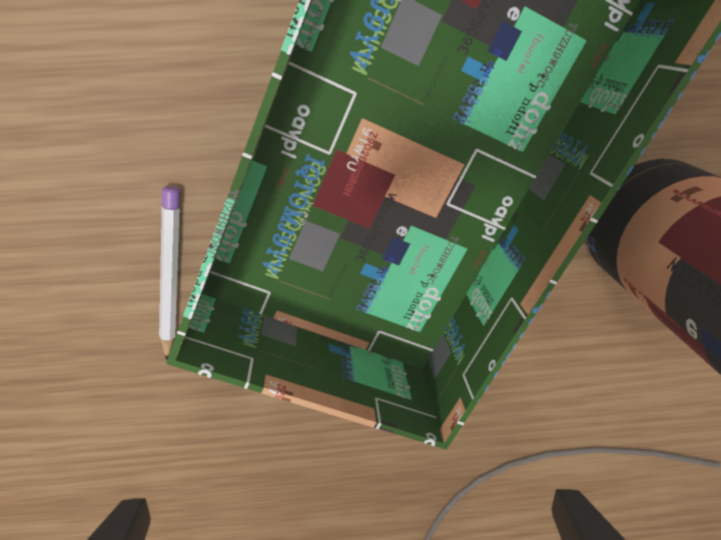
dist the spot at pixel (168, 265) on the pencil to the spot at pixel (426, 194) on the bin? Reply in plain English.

They're about 0.133 meters apart.

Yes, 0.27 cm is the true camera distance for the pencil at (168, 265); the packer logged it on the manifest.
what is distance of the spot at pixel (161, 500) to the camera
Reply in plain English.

Looks like 0.348 meters.

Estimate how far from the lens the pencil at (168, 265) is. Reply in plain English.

That 0.27 cm doesn't fit this picture. I'd estimate 0.271 meters.

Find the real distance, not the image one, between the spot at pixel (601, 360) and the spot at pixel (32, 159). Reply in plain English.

I get 0.322 meters.

